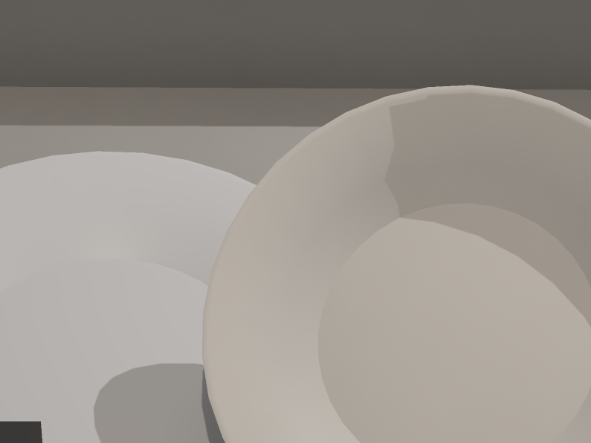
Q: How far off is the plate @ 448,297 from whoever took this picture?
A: 104 cm
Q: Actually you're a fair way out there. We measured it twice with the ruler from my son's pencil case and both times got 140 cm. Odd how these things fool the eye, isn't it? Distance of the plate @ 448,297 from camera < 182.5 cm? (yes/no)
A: yes
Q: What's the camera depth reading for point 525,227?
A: 140.3 cm
